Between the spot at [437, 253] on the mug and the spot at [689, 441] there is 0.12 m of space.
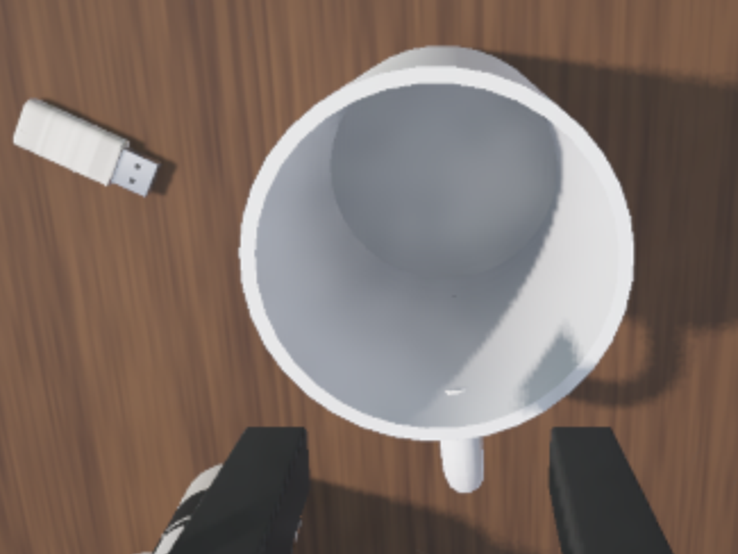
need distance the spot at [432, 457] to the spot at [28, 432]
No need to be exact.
0.15 m
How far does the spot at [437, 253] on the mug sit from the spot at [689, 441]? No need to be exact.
0.12 m
